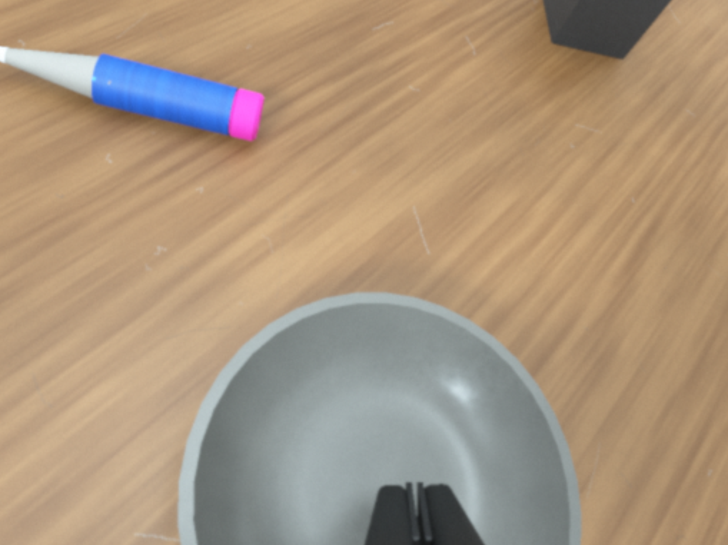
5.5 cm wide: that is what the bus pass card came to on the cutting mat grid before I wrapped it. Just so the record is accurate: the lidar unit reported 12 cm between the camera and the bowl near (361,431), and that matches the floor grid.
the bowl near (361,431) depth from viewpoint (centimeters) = 12
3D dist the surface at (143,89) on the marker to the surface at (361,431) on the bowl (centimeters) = 9.1
